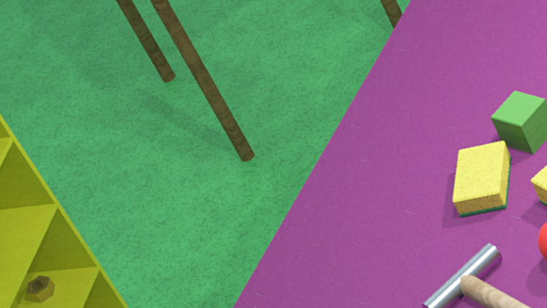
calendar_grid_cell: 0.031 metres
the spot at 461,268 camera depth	2.4 metres
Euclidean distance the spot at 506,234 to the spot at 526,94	0.2 metres
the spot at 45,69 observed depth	4.4 metres
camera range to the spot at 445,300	2.4 metres
